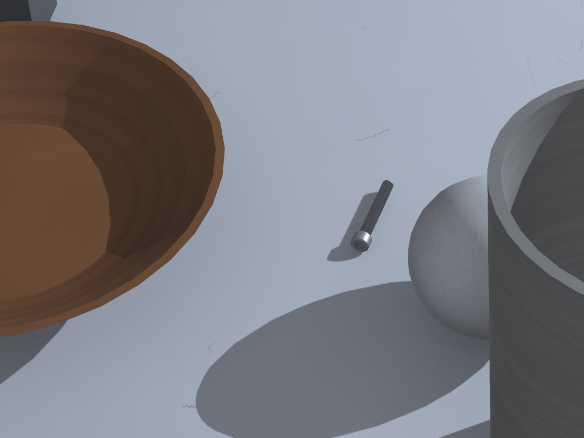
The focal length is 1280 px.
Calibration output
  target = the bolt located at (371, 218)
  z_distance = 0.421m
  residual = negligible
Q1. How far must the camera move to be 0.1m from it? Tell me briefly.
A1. That would be 0.321m.

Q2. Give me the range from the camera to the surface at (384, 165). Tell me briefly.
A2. It's 0.446m away.

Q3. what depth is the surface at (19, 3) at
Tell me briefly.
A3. The depth is 0.48m.

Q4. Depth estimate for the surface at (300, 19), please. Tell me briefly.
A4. The depth is 0.505m.

